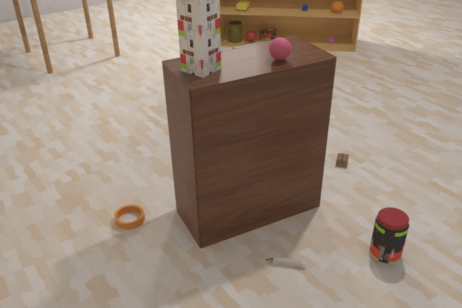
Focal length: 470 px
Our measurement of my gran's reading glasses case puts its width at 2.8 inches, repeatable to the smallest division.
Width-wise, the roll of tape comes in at 3.5 inches.
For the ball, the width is 2.1 inches.
